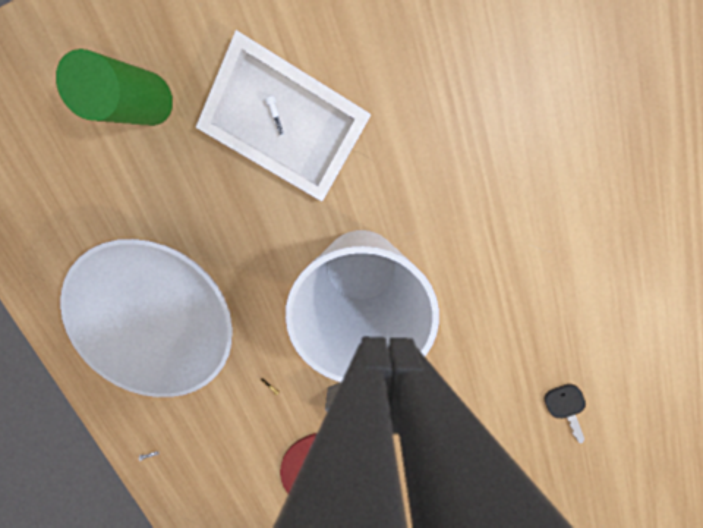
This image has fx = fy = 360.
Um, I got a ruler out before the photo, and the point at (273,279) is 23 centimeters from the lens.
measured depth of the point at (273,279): 23 centimeters
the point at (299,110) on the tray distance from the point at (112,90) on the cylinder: 8.7 centimeters
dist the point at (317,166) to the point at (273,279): 7.6 centimeters
